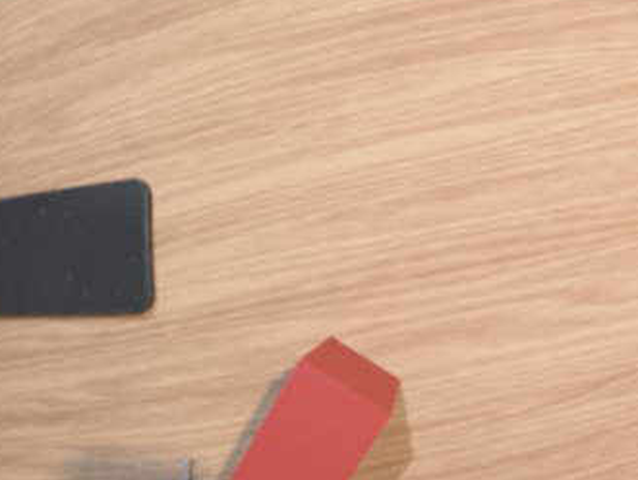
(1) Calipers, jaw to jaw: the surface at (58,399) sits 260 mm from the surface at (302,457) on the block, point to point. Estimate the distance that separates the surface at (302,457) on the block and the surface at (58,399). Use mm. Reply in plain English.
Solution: From what you told me, 260 mm.
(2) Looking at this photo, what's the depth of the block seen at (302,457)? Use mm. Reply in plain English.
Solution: Depth: 285 mm.
